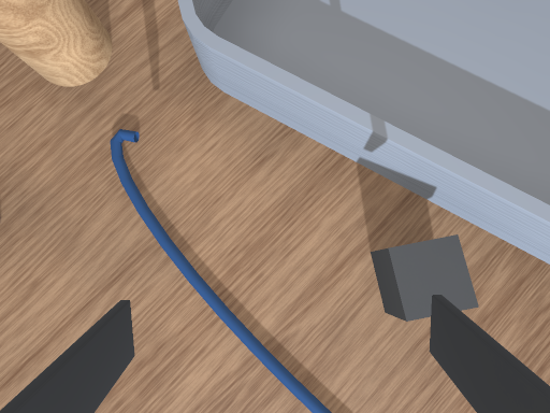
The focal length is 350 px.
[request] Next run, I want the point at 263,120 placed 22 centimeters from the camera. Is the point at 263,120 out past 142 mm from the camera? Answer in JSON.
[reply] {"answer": true}
